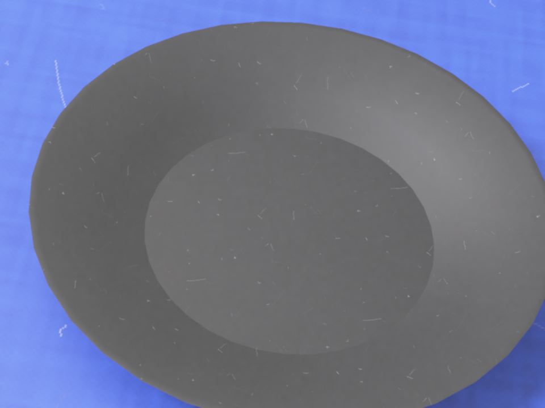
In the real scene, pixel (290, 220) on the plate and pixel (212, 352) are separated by 72 millimeters, point to point.
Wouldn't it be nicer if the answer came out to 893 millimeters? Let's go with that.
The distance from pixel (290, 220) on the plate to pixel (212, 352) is 72 millimeters.
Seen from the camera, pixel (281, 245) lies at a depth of 510 millimeters.
